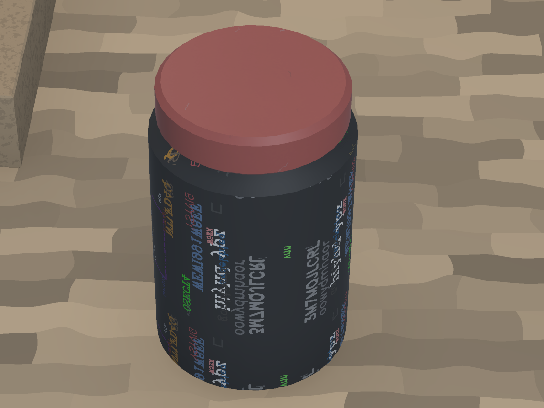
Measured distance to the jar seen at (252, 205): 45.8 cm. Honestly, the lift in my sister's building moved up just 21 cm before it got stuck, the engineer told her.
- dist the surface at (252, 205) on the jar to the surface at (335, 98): 3.7 cm
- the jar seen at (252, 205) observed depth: 45.8 cm
